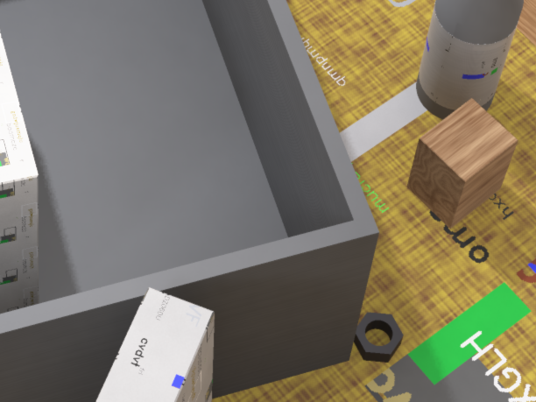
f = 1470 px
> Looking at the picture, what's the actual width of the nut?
2.7 centimetres.
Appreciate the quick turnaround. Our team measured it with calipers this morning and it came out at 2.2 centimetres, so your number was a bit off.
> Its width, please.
2.2 centimetres.
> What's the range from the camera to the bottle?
72.1 centimetres.
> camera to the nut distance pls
72.3 centimetres.
